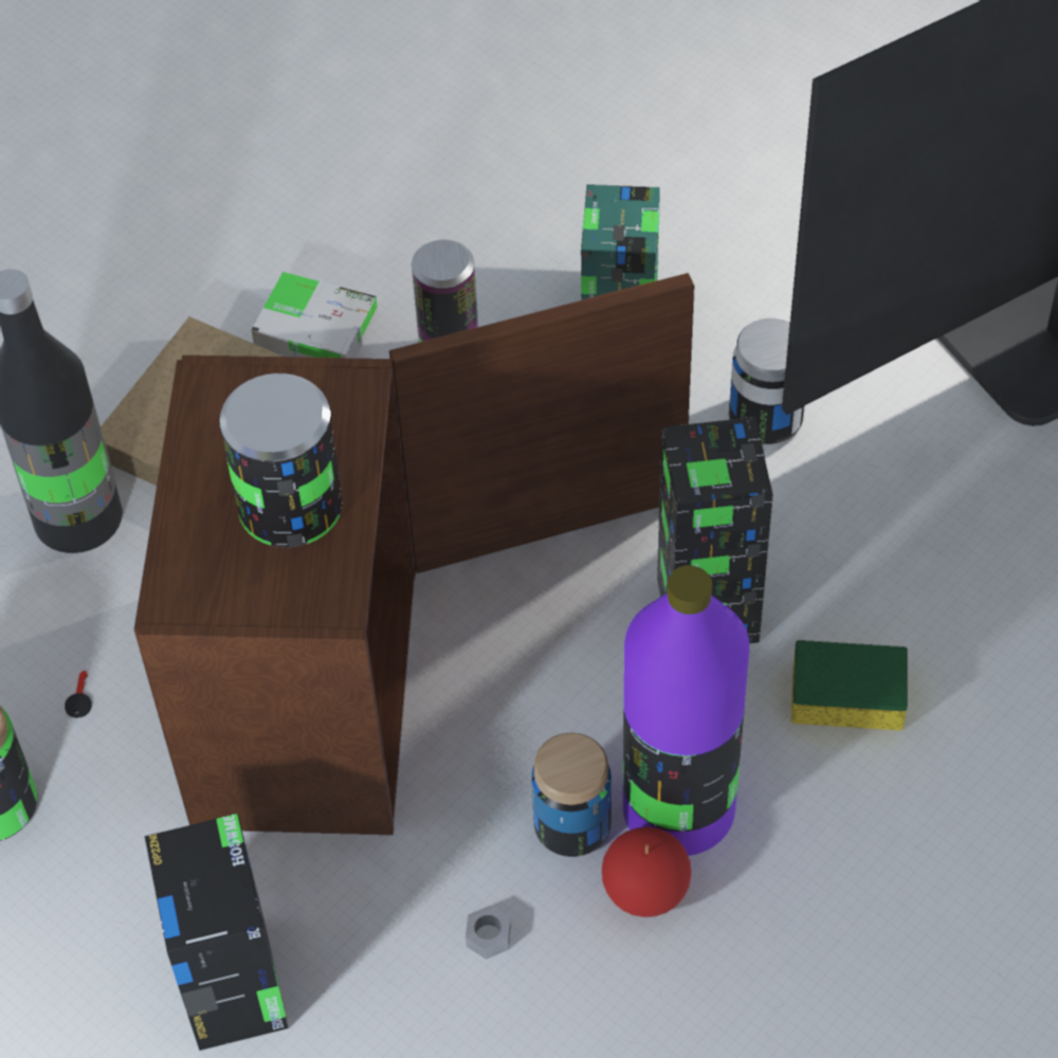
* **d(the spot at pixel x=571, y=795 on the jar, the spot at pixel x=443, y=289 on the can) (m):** 0.48
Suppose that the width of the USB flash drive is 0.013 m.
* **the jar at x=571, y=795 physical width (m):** 0.06
